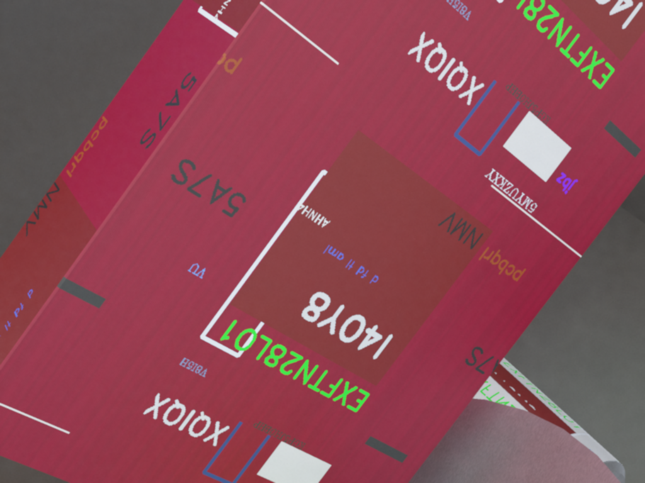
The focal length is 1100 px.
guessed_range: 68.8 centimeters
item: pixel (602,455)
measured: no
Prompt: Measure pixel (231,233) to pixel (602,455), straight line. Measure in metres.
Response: 0.299

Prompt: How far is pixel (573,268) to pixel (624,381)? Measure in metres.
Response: 0.099

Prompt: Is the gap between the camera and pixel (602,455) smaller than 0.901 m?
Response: yes

